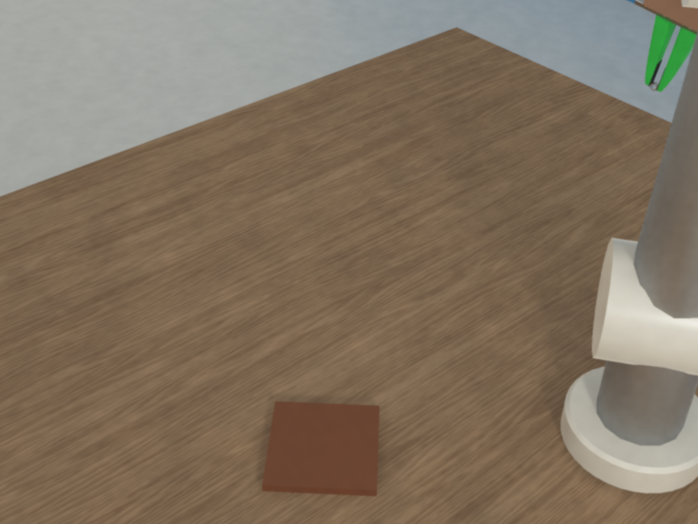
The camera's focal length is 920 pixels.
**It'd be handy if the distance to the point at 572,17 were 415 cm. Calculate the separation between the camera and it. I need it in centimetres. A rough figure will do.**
Looks like 370 cm.

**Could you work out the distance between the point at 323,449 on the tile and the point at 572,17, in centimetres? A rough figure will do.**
Around 318 cm.

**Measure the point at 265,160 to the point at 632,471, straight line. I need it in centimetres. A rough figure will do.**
That's roughly 69 cm.

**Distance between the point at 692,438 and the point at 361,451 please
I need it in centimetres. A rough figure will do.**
31 cm

